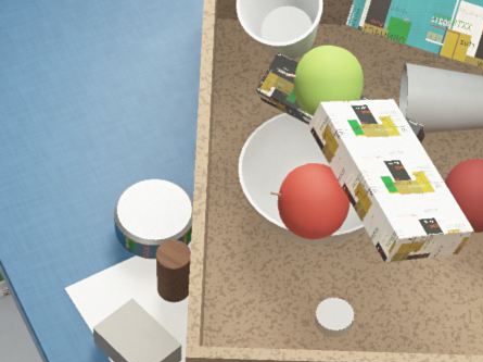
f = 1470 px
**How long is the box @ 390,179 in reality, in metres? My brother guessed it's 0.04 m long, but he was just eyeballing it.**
Approximately 0.19 m

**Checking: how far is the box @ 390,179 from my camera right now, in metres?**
Approximately 1.42 m

